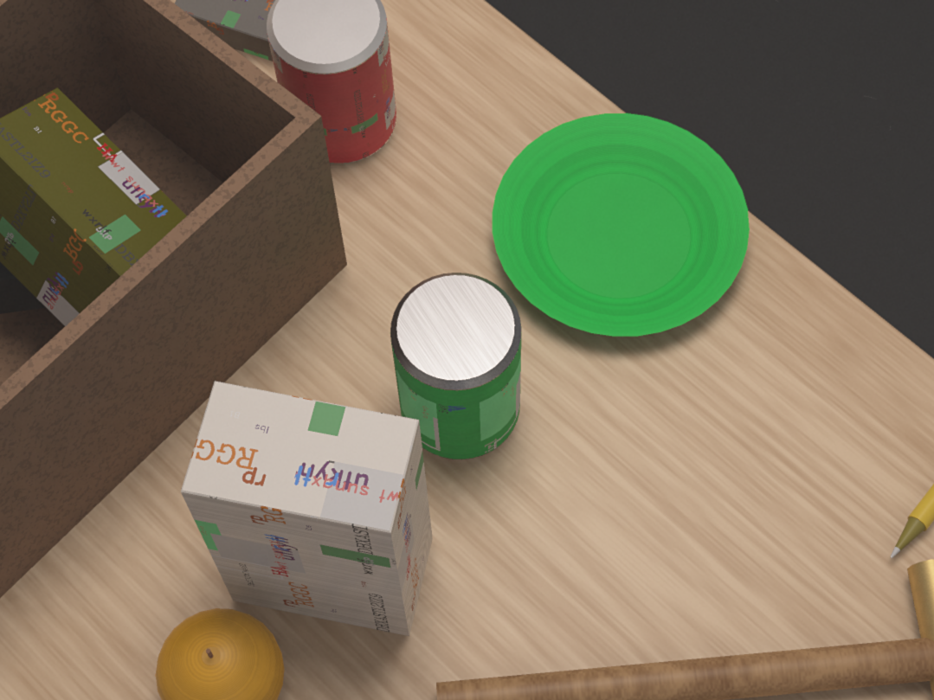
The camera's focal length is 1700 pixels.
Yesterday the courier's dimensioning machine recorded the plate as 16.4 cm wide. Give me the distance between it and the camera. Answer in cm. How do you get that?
True size ≈ 16.4 cm (your figure)
Opposite edges: (492, 224), (749, 224)
Size in pixels = 749 − 492 = 257 px
Depth = focal length × true size ÷ size in pixels = 1700 × 16.4 ÷ 257 = 108.5 cm
